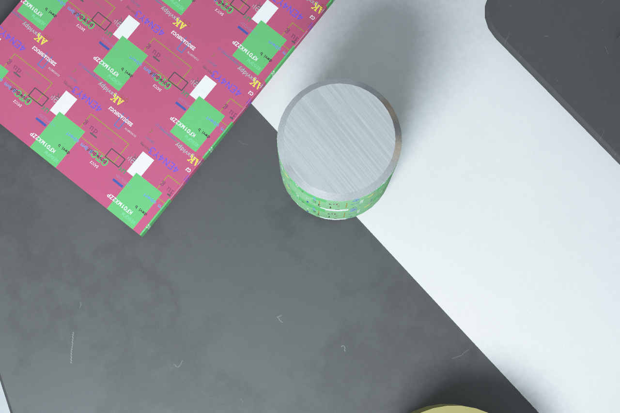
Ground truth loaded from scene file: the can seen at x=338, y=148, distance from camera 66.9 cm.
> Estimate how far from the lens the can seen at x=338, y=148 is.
66.9 cm.
